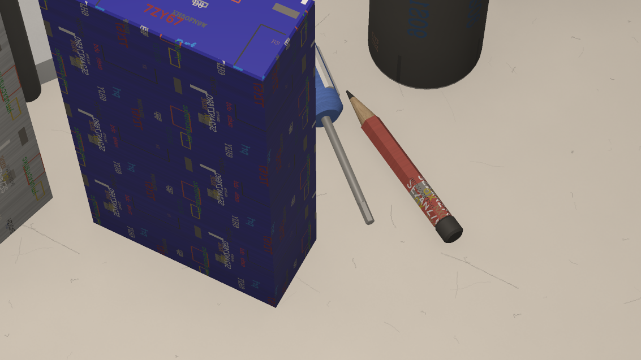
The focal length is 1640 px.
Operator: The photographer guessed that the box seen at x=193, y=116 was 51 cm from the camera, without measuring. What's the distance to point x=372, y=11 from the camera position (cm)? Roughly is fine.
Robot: 73 cm
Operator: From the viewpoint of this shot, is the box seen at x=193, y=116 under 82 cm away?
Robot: yes
